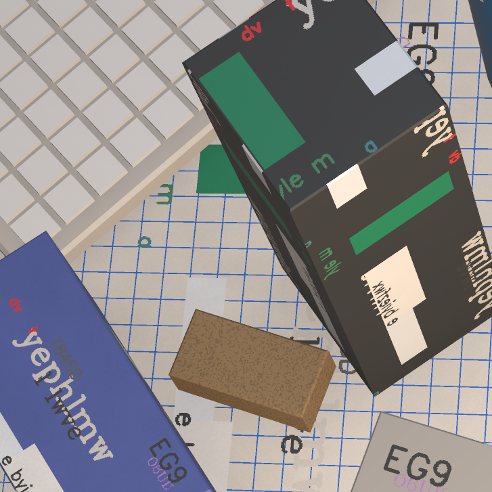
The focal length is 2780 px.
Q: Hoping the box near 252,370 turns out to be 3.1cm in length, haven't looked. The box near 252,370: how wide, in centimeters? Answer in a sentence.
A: The span of the box near 252,370 from edge to edge is 3.4 cm.
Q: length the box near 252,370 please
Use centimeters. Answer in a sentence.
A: The overall length of the box near 252,370 works out to 6.4 cm.
